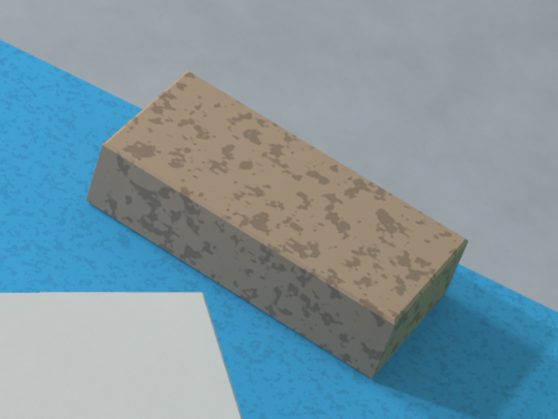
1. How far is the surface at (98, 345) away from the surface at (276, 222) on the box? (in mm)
They're about 83 mm apart.
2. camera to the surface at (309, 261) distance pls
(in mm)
The camera is 649 mm from the surface at (309, 261).
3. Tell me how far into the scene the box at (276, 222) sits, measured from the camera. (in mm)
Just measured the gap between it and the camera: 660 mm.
That's given as 660 mm.
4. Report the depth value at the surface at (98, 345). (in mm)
Depth: 592 mm.
